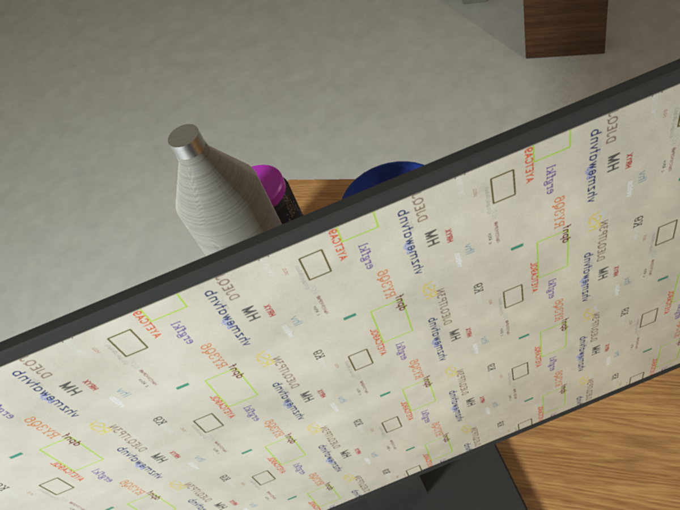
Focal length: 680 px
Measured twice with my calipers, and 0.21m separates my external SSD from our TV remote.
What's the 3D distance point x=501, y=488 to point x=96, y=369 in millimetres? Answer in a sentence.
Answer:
The segment joining point x=501, y=488 and point x=96, y=369 has a length of 444 mm.
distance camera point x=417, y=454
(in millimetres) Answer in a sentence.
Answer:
The z-distance from the camera to point x=417, y=454 is 567 mm.
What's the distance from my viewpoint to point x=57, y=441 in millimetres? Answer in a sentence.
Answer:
Point x=57, y=441 has a depth from the camera of 396 mm.
